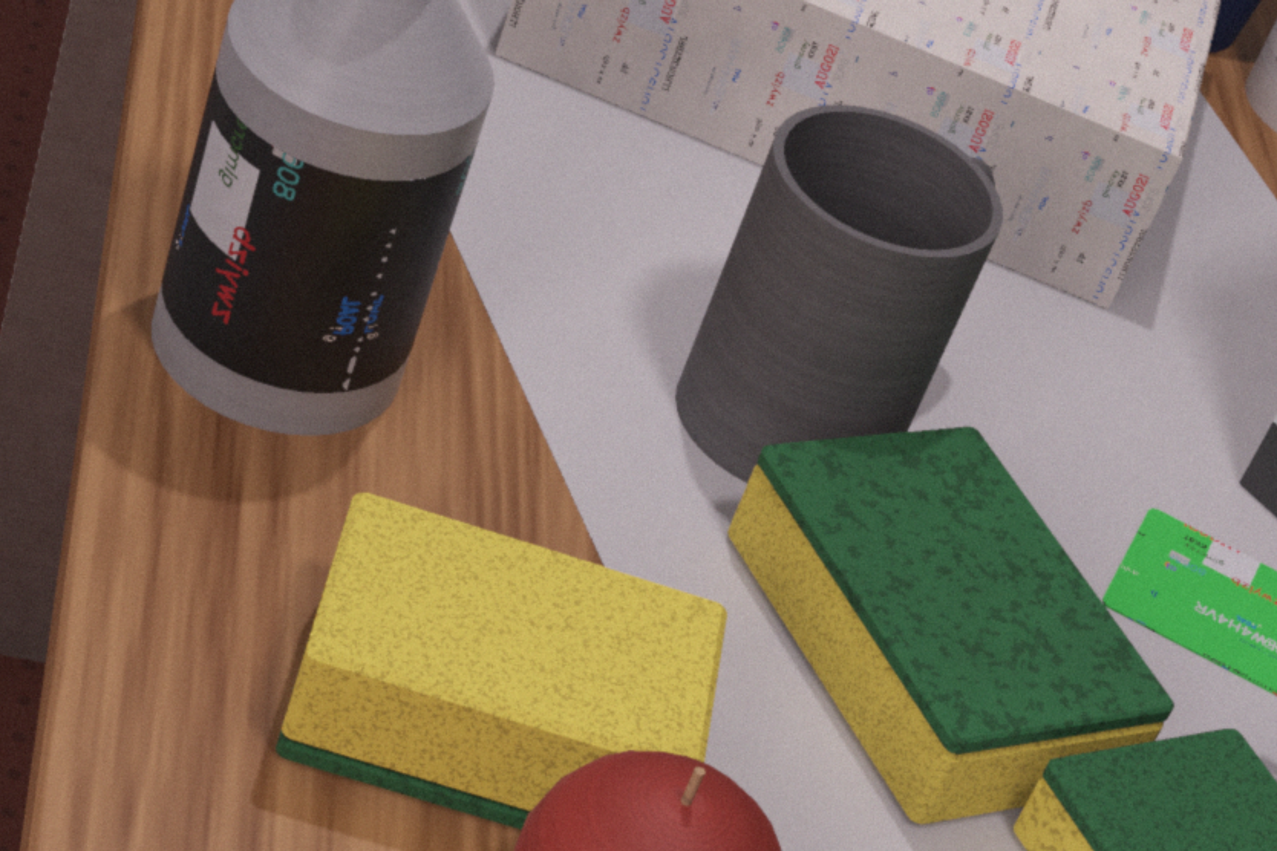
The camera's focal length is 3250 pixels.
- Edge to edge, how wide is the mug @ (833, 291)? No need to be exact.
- Just about 6 centimeters.
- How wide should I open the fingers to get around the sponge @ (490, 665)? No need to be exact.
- 10 centimeters
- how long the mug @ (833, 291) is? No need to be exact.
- Around 10 centimeters long.
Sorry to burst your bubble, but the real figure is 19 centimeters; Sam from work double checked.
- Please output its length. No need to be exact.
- It's 19 centimeters.
